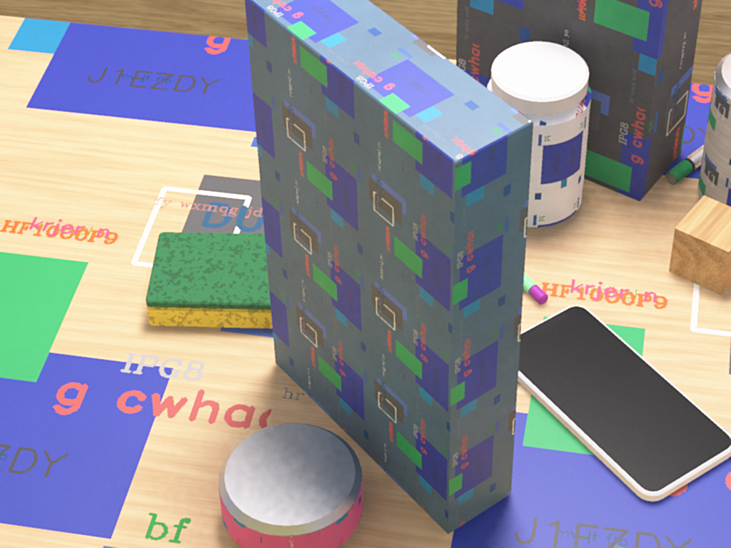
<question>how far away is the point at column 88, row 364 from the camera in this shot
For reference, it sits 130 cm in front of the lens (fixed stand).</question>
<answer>130 cm.</answer>
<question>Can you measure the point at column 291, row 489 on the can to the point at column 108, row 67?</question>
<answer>Approx. 55.7 cm.</answer>
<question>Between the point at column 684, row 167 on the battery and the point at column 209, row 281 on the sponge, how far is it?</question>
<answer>Approx. 41.2 cm.</answer>
